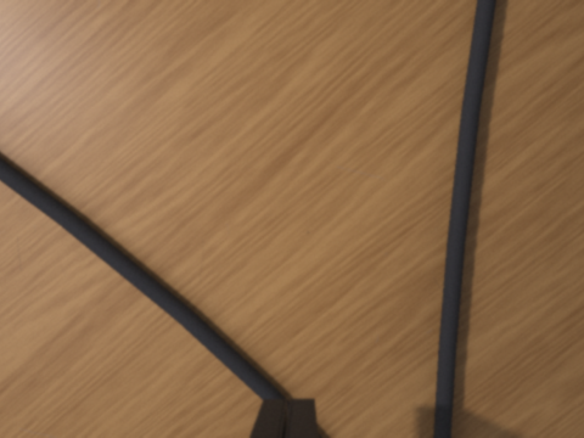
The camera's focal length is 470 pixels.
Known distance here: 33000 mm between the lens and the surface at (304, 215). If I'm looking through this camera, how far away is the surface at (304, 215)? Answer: It looks closer to 181 mm, so I'd double-check that 33000 mm.
